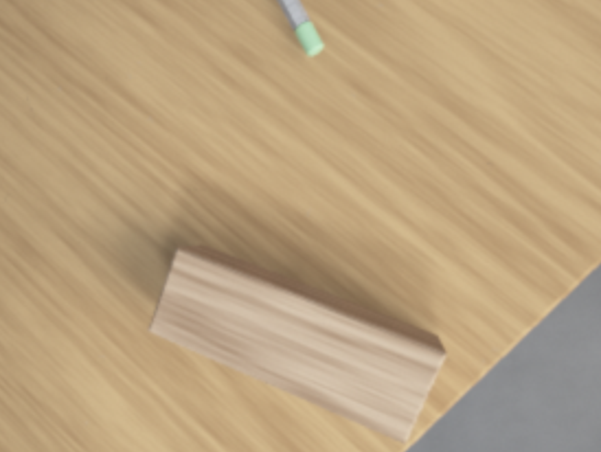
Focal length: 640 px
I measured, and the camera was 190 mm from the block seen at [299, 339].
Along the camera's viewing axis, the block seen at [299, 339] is 190 mm out.
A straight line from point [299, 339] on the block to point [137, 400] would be 80 mm long.
